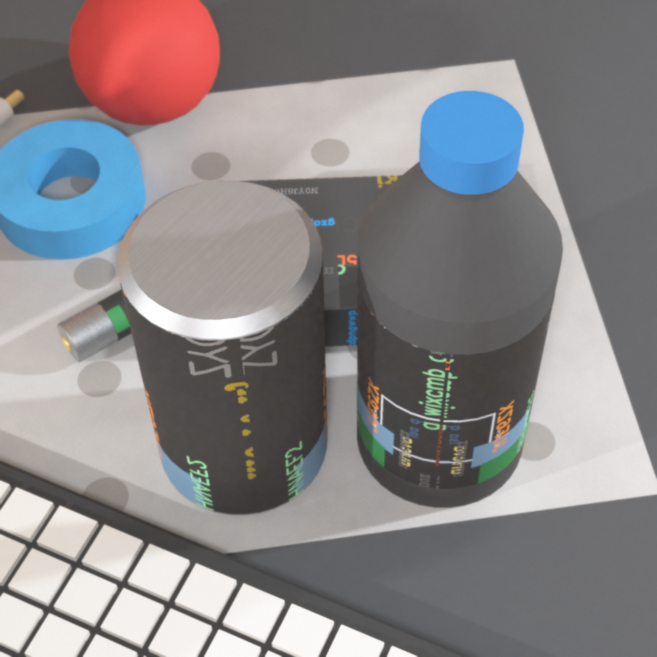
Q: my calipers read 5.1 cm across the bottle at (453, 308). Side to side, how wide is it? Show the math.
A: Actual size = 5.1 cm (given)
There's nothing to calculate: the width is 5.1 cm.
